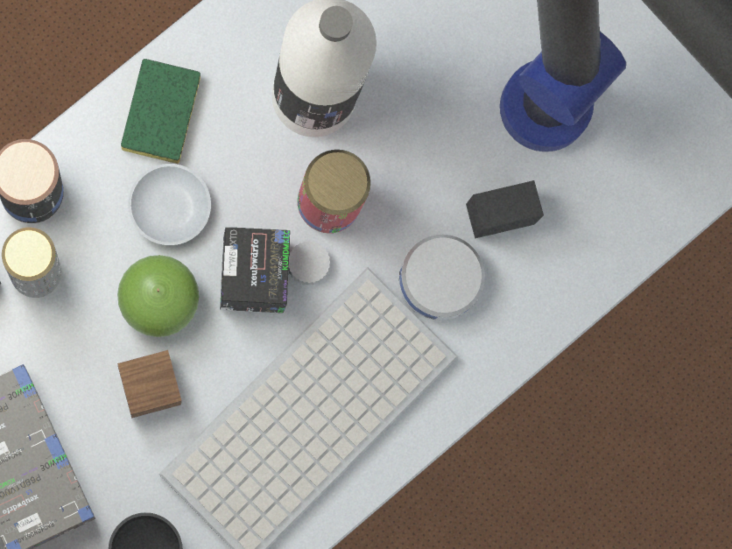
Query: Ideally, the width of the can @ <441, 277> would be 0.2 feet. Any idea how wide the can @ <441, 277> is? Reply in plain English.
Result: Something like 0.3 feet.
